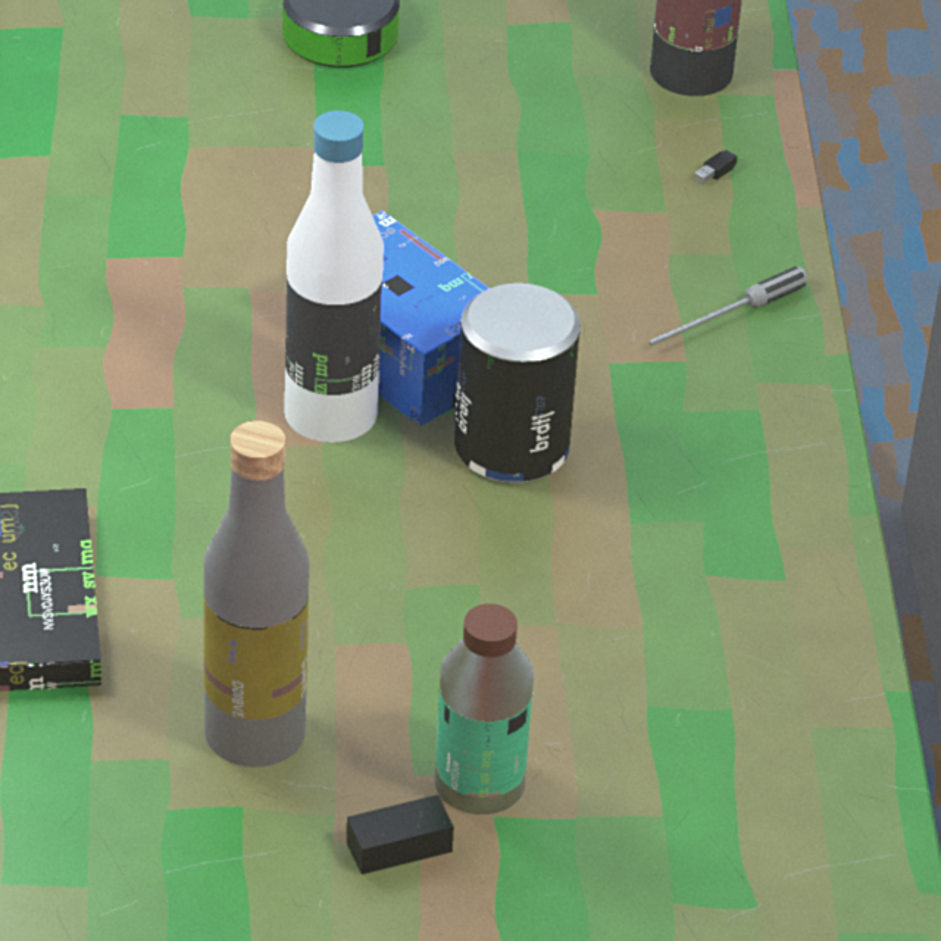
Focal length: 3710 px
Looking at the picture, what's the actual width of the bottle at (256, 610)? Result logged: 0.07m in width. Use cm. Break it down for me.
Actual size: about 7.0 cm (from the question)
There's nothing to calculate: the width is 7.0 cm.
